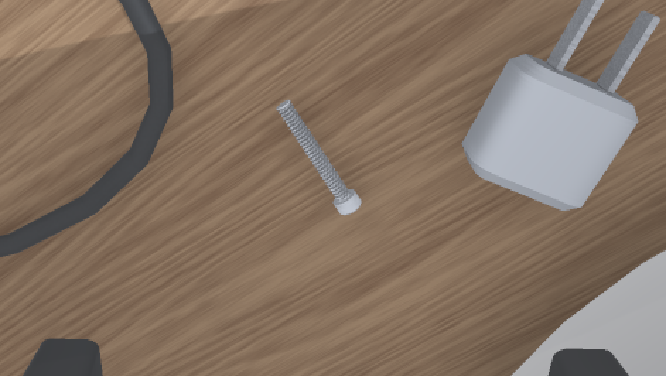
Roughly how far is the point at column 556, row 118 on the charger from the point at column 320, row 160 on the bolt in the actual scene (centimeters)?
It's about 5.3cm.
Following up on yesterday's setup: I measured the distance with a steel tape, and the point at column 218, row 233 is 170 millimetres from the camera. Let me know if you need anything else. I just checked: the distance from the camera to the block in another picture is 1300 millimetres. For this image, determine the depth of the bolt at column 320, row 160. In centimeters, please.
It's 15.9cm away.
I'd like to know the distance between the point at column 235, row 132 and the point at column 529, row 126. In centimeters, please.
It comes to 6.2cm.
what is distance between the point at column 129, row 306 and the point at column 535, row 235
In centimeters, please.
It comes to 10cm.
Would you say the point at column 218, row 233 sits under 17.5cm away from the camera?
Yes
